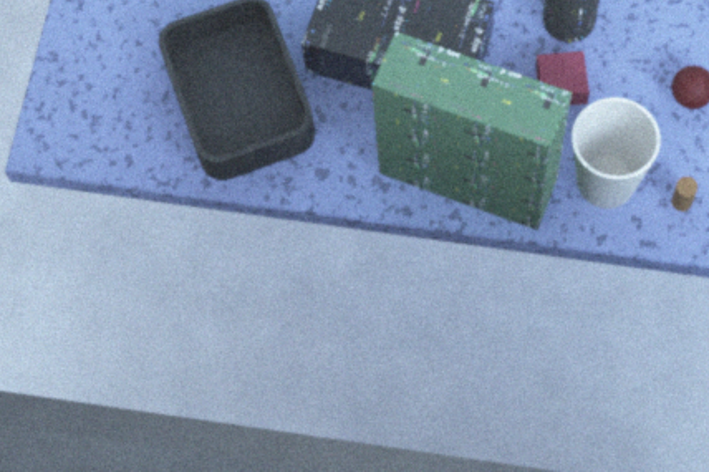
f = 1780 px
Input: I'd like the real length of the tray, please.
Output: About 0.16 metres.
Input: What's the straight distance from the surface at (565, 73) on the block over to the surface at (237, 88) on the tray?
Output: About 0.32 metres.
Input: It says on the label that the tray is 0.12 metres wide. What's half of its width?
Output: 0.06 metres.
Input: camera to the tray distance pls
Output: About 1.8 metres.
